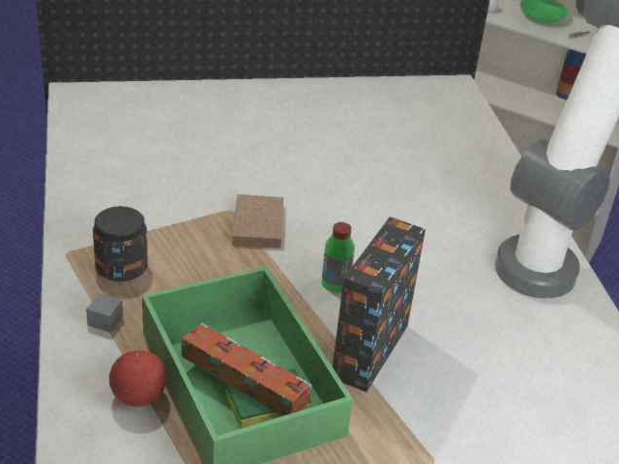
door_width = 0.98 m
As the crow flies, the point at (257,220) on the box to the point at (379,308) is 0.44 m.
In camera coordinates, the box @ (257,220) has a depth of 1.74 m.
